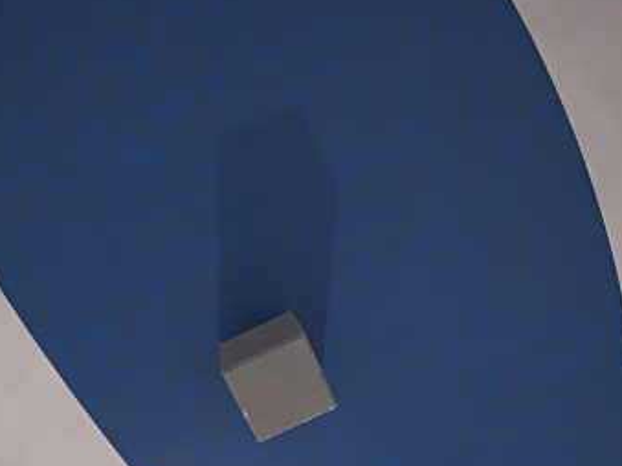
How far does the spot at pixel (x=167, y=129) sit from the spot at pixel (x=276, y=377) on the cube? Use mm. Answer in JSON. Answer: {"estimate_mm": 104}
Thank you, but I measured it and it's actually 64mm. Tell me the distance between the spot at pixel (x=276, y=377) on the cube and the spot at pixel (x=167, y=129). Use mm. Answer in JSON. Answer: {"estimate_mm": 64}
